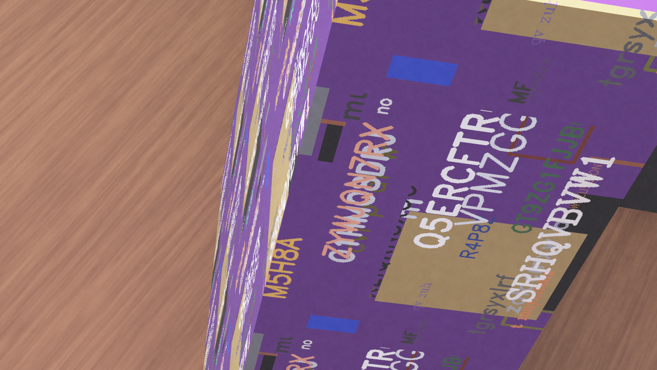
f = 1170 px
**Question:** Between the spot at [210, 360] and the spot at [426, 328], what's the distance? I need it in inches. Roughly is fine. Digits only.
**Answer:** 7

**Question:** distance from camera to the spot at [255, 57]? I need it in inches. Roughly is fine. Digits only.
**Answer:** 14

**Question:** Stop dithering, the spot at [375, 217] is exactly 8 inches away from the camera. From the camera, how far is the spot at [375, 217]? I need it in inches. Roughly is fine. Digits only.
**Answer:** 8

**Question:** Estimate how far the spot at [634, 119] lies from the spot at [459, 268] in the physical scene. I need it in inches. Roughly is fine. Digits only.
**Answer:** 2

